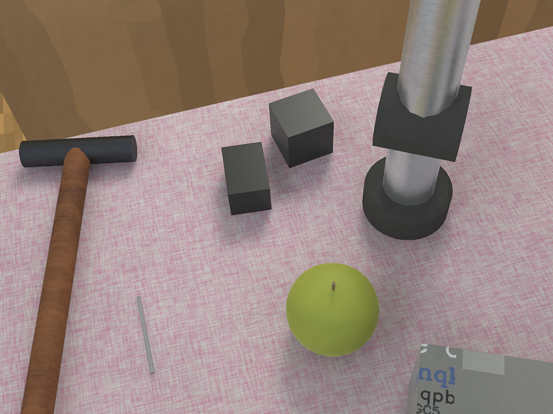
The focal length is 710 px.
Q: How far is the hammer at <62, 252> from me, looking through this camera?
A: 622 millimeters.
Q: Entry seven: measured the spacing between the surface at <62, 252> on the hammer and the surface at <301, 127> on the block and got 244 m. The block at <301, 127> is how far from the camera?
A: 662 millimeters.
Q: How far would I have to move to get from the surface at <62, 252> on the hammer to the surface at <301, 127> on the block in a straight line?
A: About 244 millimeters, going by the photo. Is 244 m a typo?
